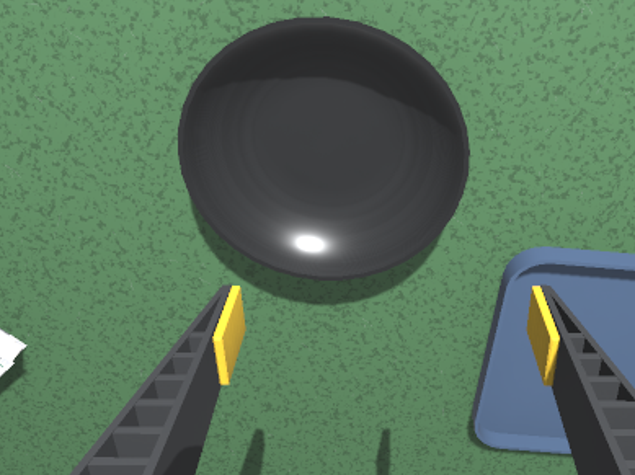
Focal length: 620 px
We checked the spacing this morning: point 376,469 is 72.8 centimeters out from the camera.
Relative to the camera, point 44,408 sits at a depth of 72 centimeters.
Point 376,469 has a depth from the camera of 72.8 centimeters.
